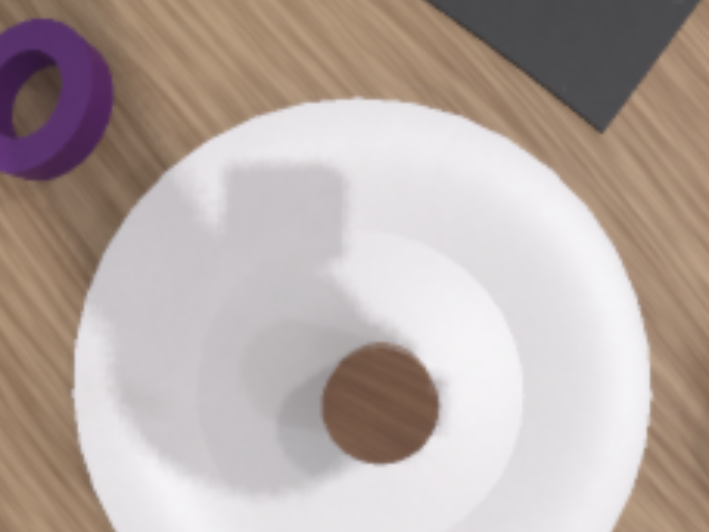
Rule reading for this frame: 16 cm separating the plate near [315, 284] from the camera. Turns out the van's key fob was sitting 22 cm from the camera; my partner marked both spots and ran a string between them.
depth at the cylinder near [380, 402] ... 13.8 cm
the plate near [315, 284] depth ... 16 cm
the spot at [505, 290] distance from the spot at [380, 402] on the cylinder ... 4.2 cm
